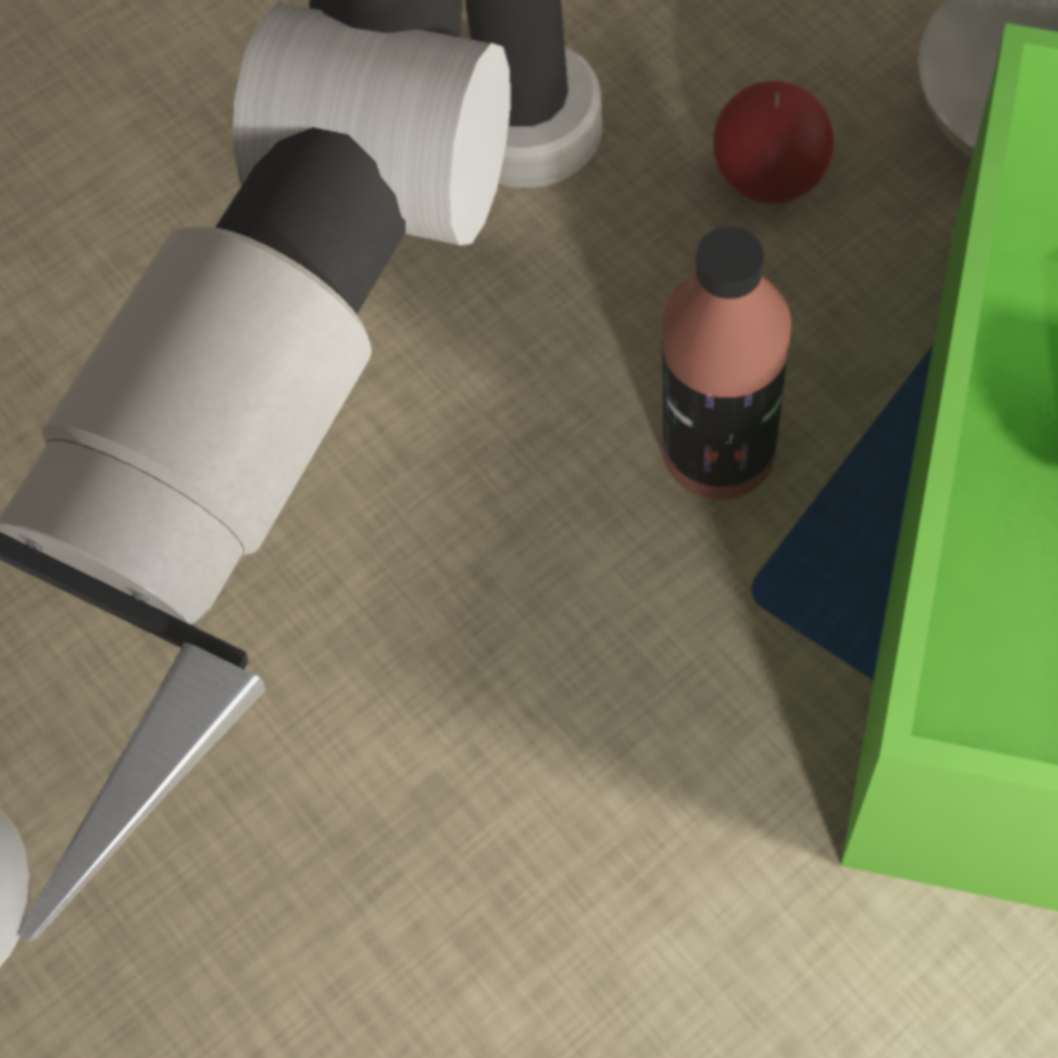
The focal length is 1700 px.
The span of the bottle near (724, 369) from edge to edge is 58 mm.
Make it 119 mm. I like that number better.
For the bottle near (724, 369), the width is 58 mm.
